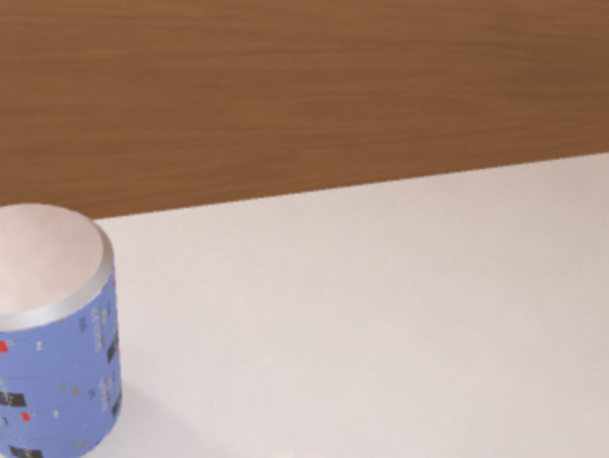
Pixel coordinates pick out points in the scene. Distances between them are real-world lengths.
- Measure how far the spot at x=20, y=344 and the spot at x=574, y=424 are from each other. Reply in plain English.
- Straight-line distance, the spot at x=20, y=344 to the spot at x=574, y=424: 337 mm.
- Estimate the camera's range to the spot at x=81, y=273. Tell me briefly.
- The spot at x=81, y=273 sits 187 mm from the camera.
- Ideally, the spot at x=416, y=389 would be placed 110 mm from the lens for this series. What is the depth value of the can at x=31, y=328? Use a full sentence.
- The z-distance from the camera to the can at x=31, y=328 is 171 mm.
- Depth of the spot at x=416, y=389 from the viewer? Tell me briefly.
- The depth at the spot at x=416, y=389 is 328 mm.
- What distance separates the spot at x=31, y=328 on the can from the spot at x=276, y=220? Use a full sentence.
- Between the spot at x=31, y=328 on the can and the spot at x=276, y=220, the distance is 266 mm.
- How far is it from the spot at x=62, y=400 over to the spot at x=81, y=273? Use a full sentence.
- Measured in 3D, the distance from the spot at x=62, y=400 to the spot at x=81, y=273 is 62 mm.
